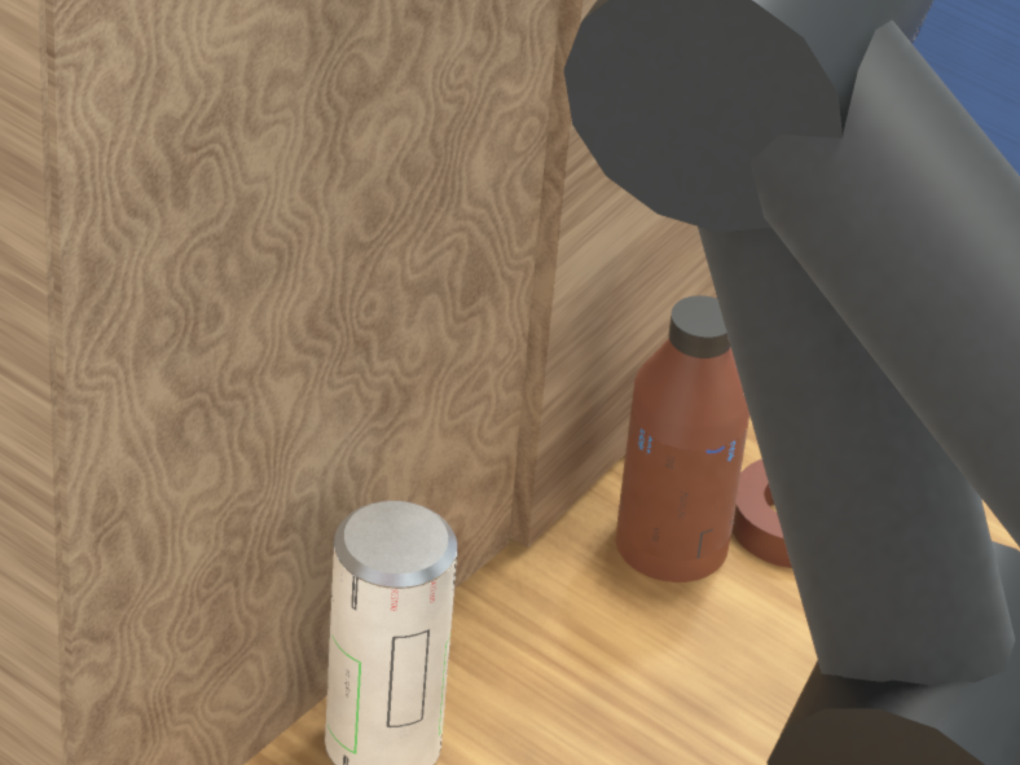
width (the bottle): 0.2ft.
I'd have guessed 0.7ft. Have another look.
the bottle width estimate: 0.2ft.
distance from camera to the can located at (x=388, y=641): 4.5ft.
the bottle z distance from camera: 4.8ft.
